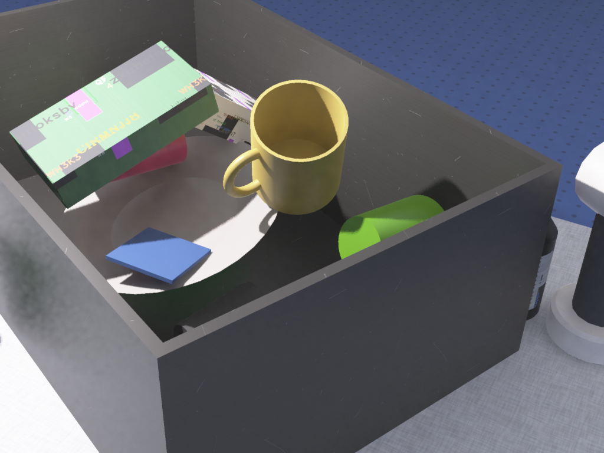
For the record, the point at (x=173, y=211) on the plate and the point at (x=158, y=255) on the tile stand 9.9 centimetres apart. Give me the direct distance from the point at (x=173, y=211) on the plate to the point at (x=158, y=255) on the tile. 9.9 centimetres.
